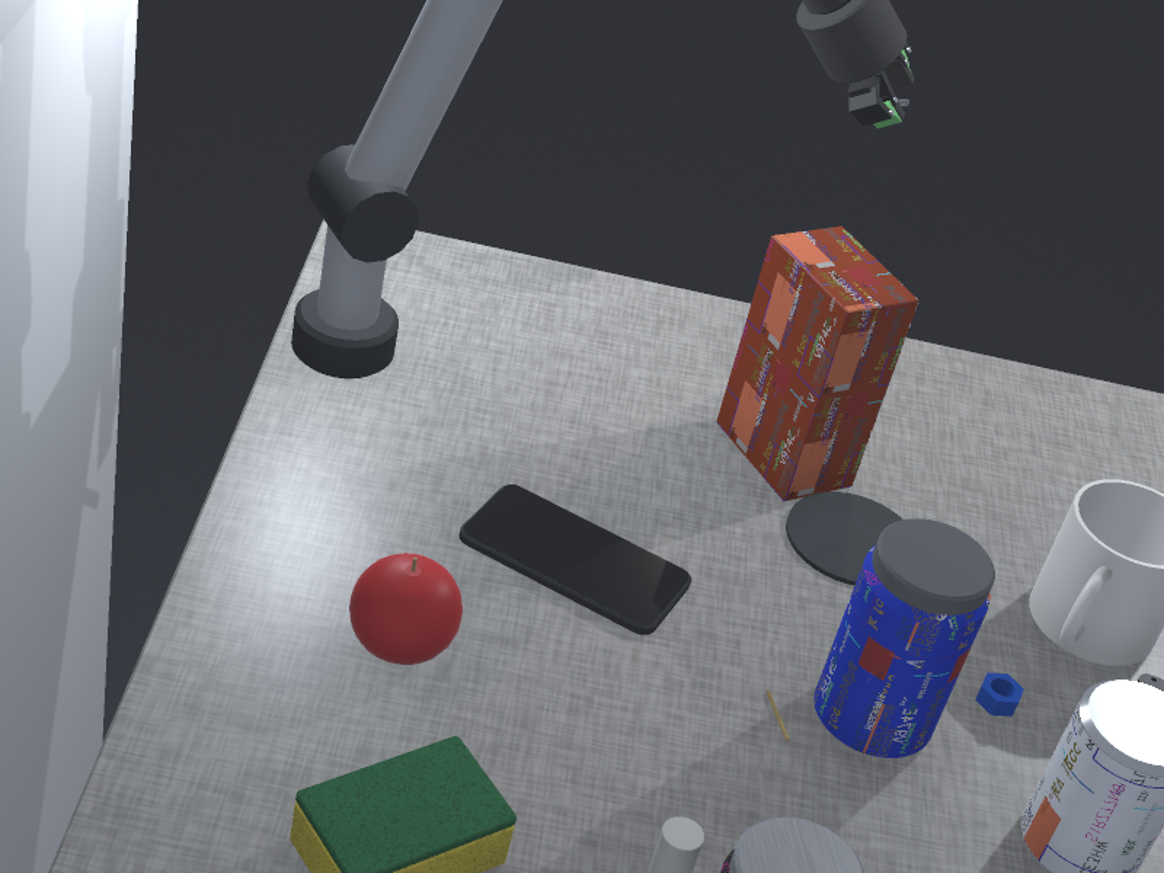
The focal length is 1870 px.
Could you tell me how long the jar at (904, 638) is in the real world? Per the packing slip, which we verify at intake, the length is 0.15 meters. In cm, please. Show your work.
Actual size ≈ 15.0 cm (from the question)
No estimate is needed, so the answer is 15.0 cm.
